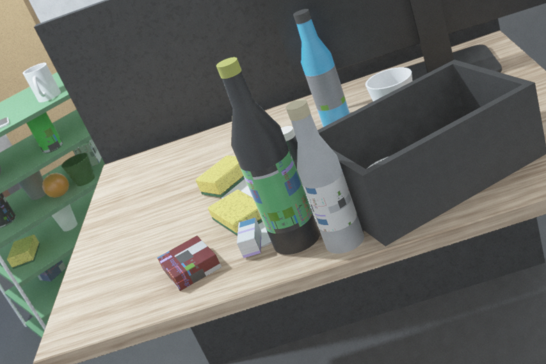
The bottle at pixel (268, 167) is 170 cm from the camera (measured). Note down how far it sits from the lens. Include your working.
Depth ≈ 170.0 cm (from the question)
There's nothing to calculate: the depth is 170.0 cm.
